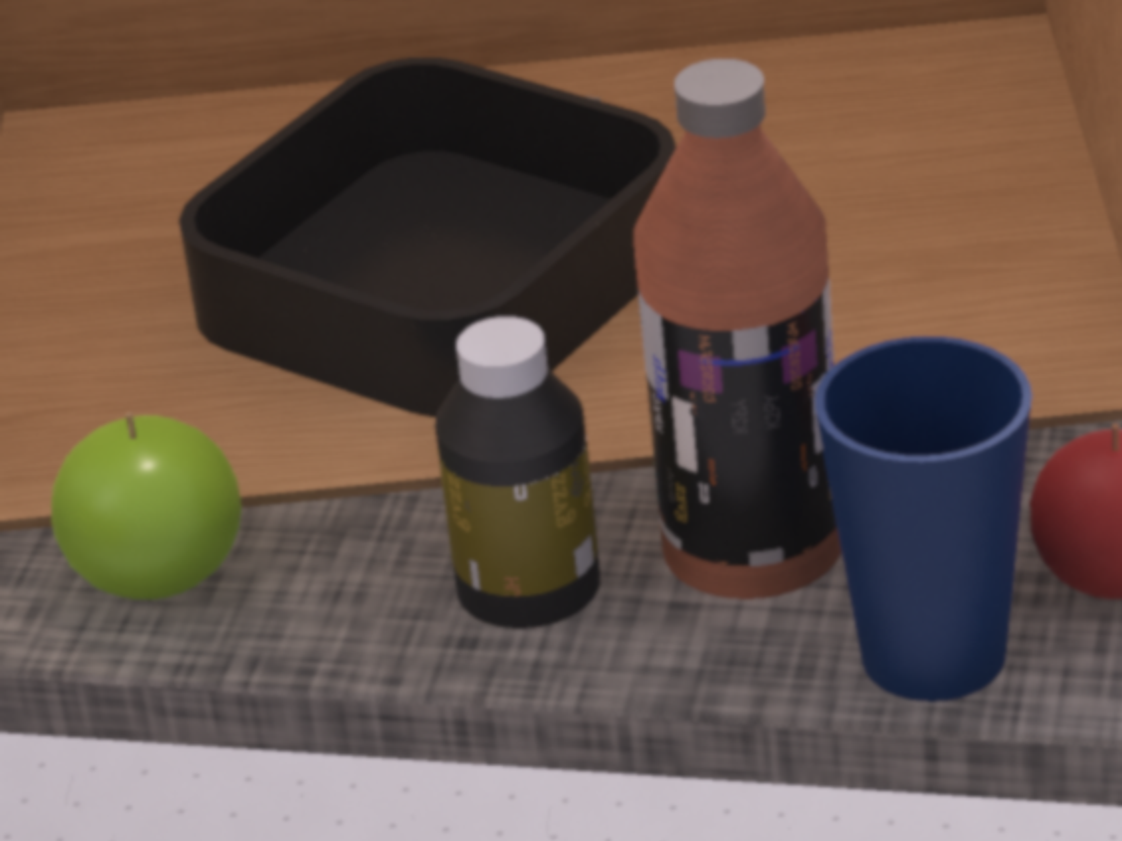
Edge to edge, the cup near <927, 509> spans 0.06 m.
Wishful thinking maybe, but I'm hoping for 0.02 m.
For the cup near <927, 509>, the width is 0.06 m.
